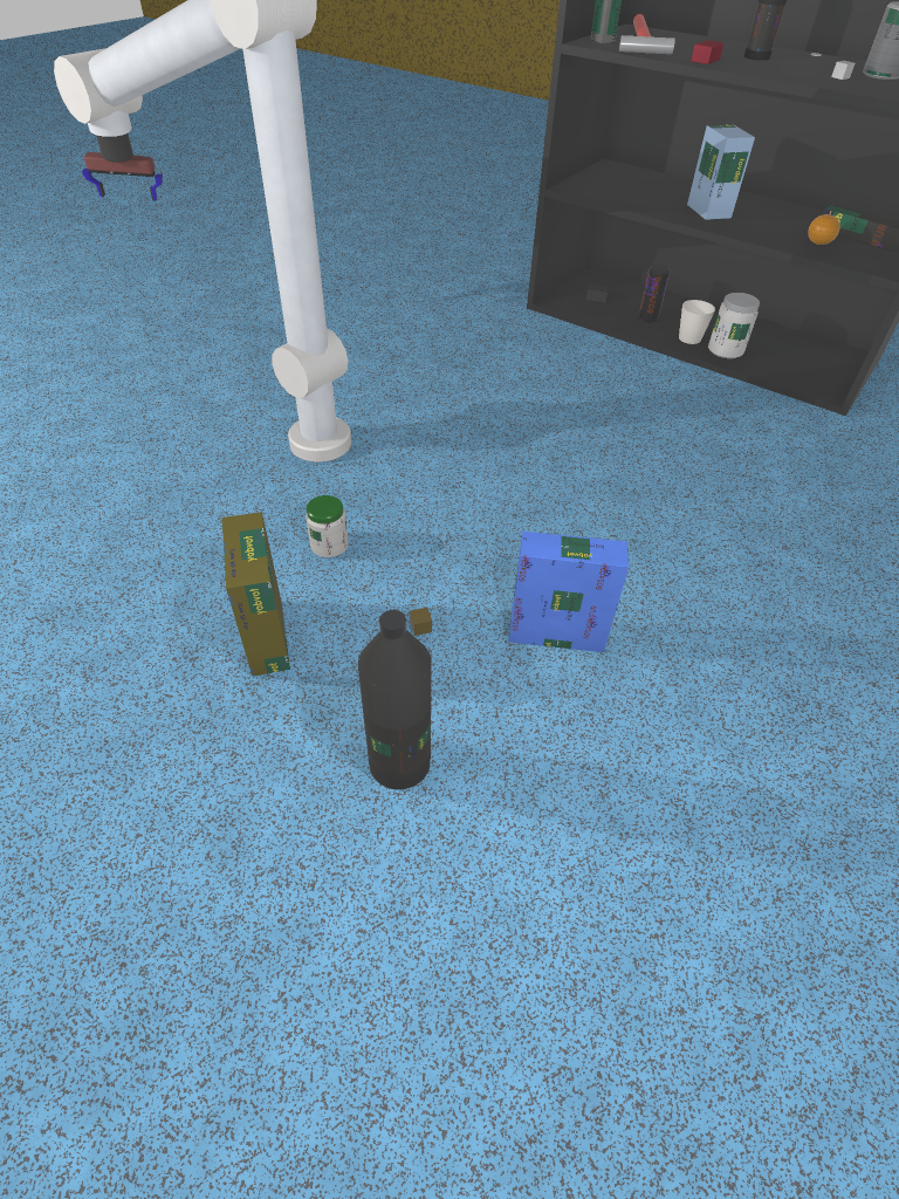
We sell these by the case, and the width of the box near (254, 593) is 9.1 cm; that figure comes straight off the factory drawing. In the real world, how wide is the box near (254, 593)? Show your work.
Actual size = 9.1 cm, as given
So the width is 9.1 cm.
